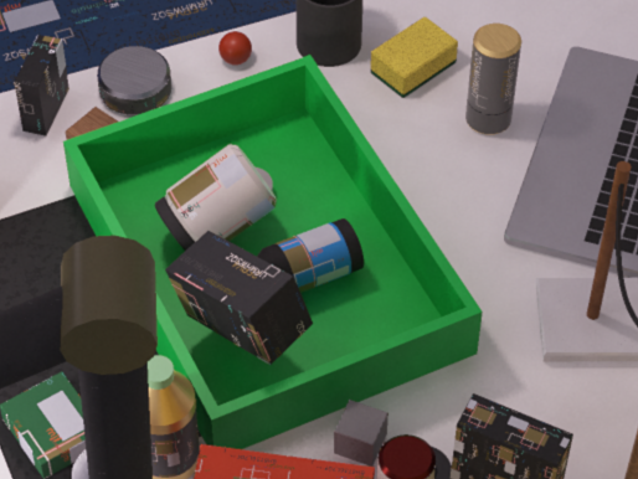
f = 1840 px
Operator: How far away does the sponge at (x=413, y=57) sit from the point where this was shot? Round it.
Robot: About 2.1m.
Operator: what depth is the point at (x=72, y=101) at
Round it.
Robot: About 2.1m.
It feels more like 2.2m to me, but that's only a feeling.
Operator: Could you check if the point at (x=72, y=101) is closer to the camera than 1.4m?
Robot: No.
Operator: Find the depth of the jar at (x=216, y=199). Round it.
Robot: About 1.9m.
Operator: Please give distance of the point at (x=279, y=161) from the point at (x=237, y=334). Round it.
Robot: About 0.3m.
